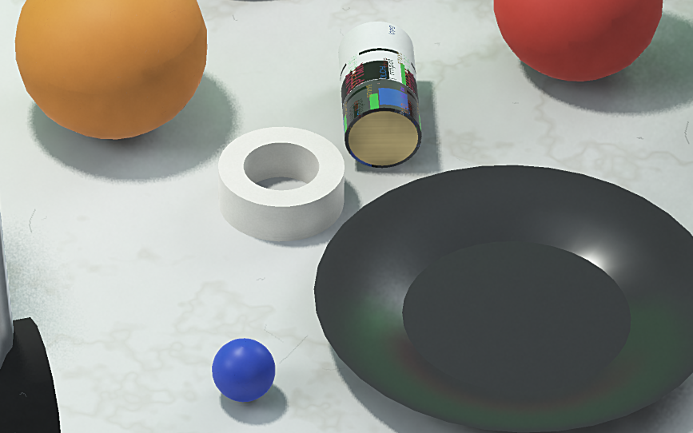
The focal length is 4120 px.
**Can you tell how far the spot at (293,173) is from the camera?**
1.76 metres

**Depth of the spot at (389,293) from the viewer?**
1.69 metres

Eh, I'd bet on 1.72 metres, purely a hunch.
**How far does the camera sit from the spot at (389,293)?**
1.69 metres

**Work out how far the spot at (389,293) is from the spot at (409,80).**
0.12 metres

